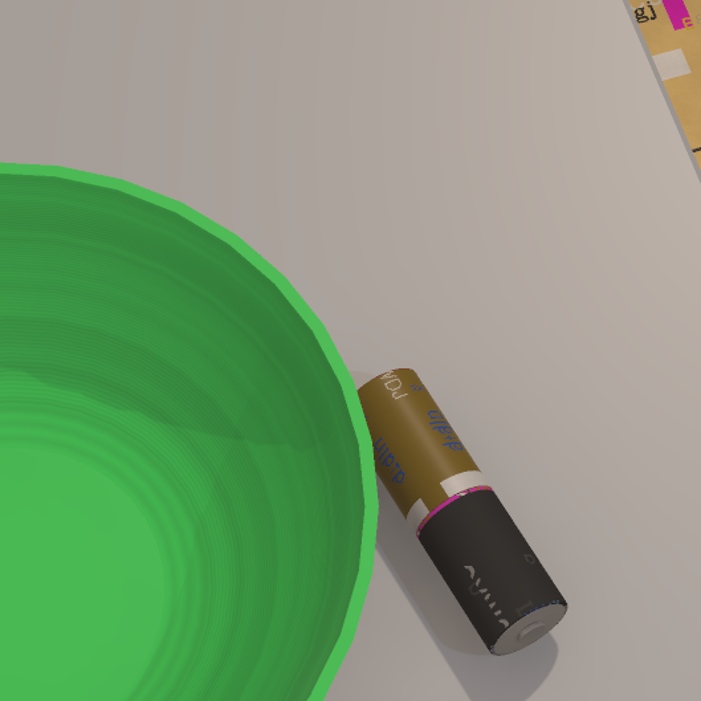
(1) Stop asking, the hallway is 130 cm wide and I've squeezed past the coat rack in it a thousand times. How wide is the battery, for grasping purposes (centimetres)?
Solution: 2
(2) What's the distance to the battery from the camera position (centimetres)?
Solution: 60
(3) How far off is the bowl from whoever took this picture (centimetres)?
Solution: 62
